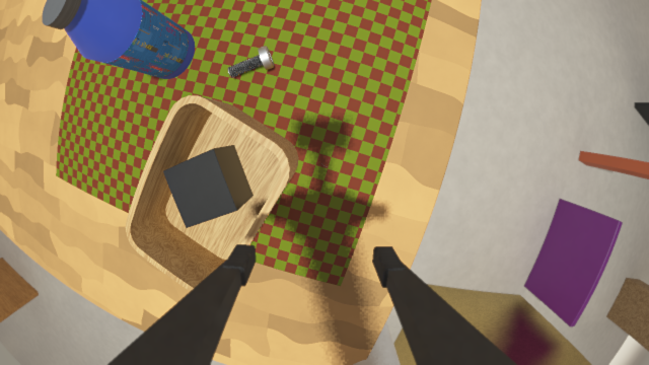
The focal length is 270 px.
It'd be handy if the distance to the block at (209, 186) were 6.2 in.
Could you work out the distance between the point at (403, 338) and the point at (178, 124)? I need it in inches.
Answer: 52 in
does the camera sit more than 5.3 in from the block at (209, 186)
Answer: yes
